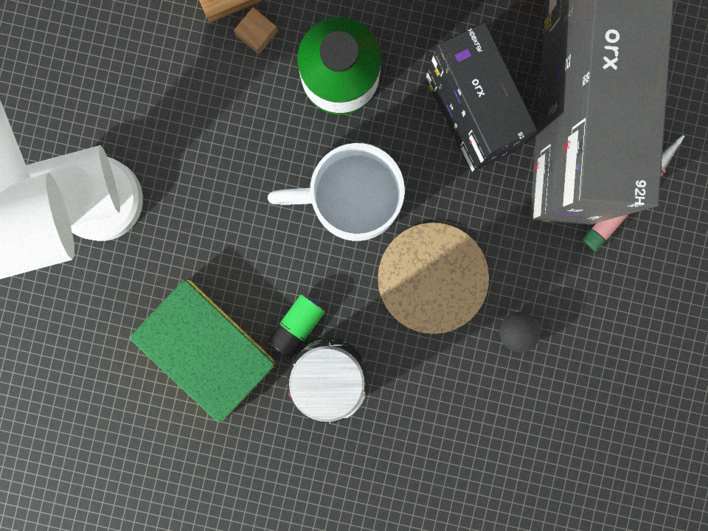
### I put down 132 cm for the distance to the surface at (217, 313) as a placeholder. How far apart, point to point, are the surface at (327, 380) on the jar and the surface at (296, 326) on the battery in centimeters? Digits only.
11.9

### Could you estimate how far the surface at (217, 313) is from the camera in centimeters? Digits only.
127.3

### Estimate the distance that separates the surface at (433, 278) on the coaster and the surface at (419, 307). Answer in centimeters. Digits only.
2.8

